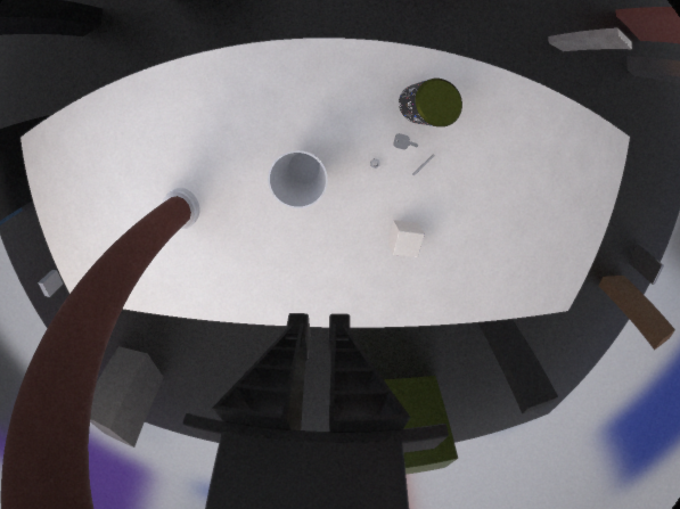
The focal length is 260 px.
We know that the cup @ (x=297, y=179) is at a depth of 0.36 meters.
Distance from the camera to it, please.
0.36 meters

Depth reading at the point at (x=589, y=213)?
0.387 meters

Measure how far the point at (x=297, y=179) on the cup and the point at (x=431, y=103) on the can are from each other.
0.208 meters

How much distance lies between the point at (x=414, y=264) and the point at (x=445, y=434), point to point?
0.396 meters

